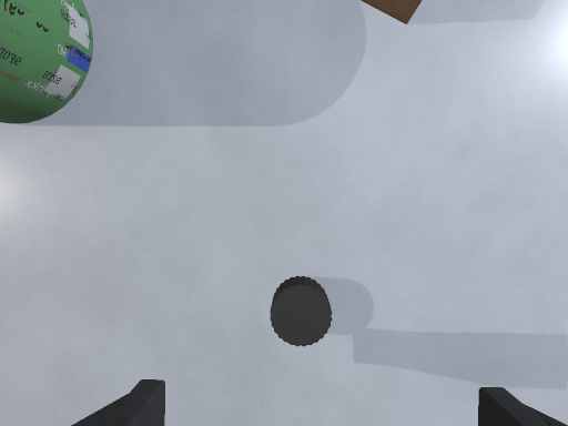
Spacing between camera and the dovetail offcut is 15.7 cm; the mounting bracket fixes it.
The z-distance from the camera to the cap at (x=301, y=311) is 15.3 cm.
